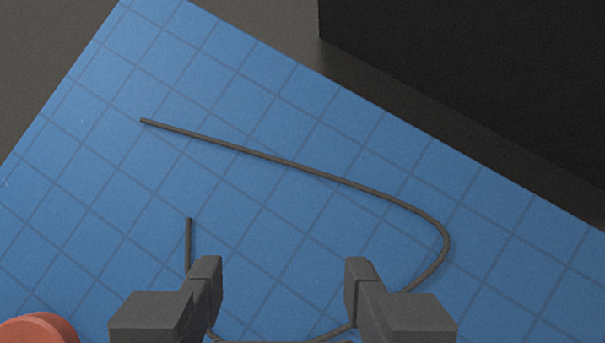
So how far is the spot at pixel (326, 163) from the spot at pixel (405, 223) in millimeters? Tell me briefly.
Around 84 mm, point to point.

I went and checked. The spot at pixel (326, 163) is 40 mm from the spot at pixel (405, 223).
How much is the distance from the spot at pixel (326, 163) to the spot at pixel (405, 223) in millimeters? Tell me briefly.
Straight line: 40 mm.

